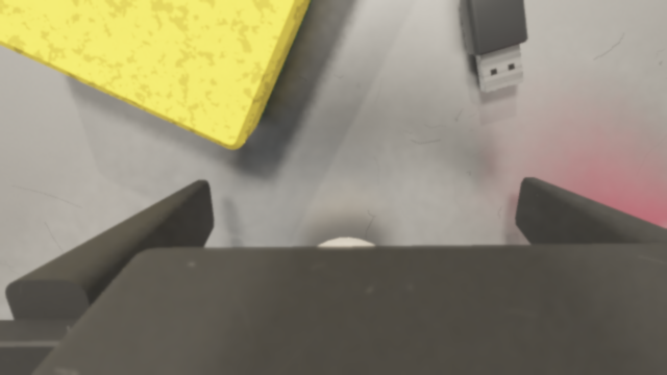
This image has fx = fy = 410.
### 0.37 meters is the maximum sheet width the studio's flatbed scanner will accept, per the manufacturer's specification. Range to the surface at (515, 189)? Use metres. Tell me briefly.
Relative to the camera, the surface at (515, 189) sits at a depth of 0.15 meters.

